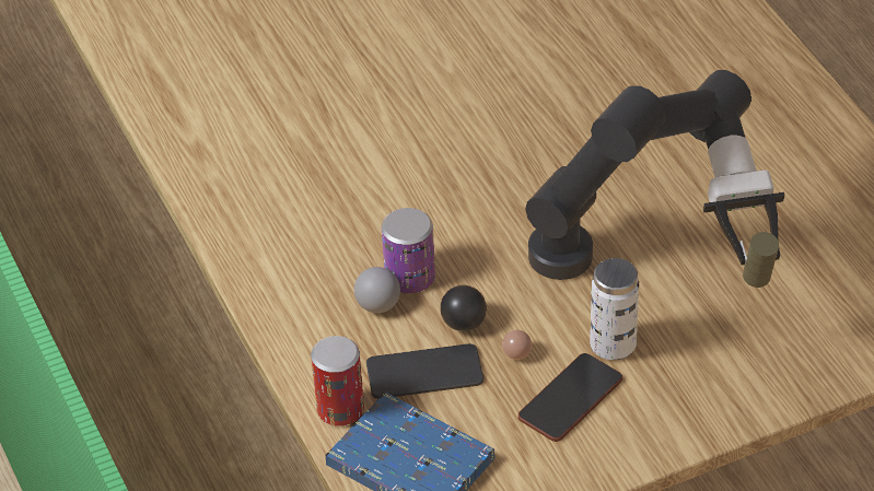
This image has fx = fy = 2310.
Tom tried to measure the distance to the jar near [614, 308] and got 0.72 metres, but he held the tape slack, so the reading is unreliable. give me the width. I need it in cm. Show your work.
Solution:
Depth ≈ 320.7 cm
Endpoints: (591, 308), (636, 309)
Span in the image = √((636 - 591)² + (309 - 308)²) = 45 px
True span = depth × span in the image / focal length = 320.7 × 45 / 2310 = 6.2 cm
